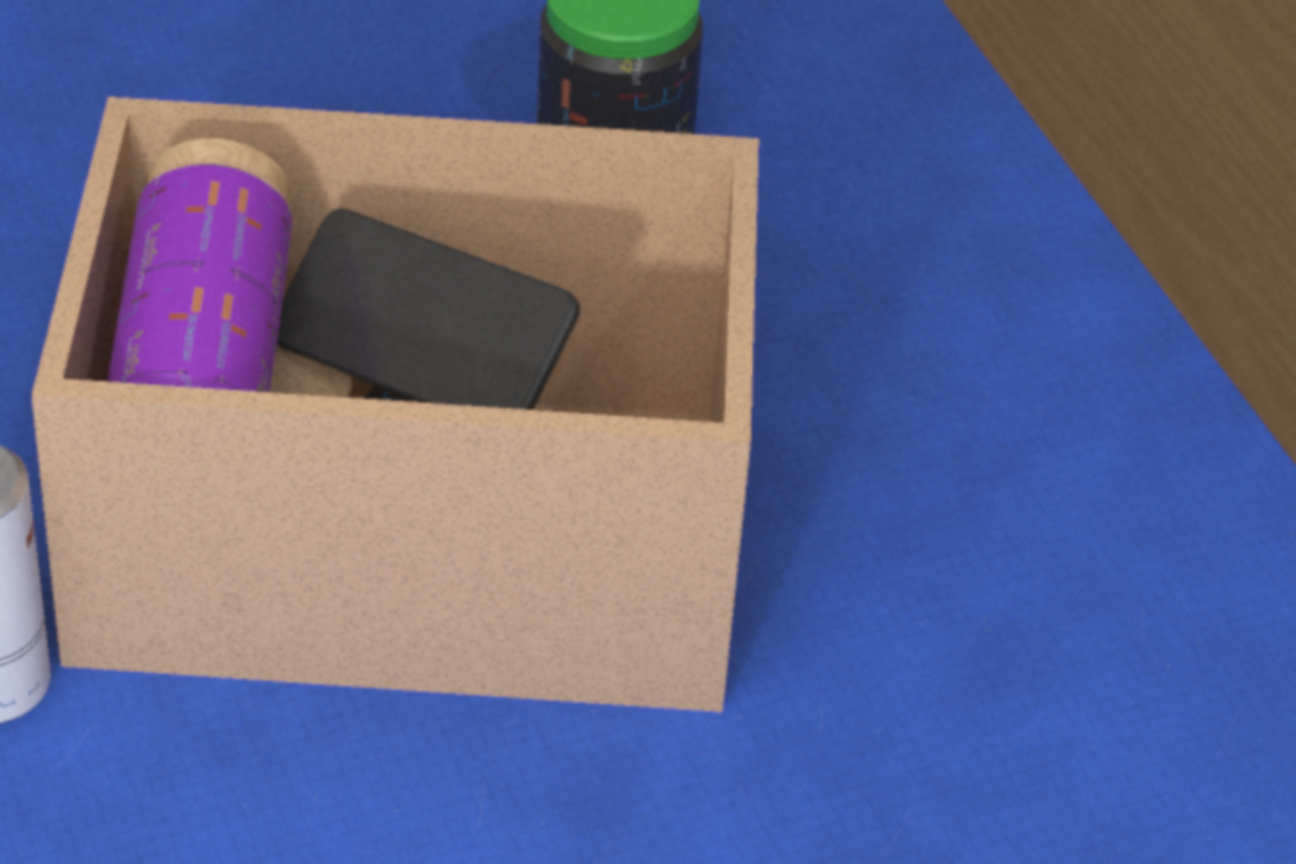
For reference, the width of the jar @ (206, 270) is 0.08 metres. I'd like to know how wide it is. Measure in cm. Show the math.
True size = 8.0 cm (as stated)
No estimate is needed, so the answer is 8.0 cm.
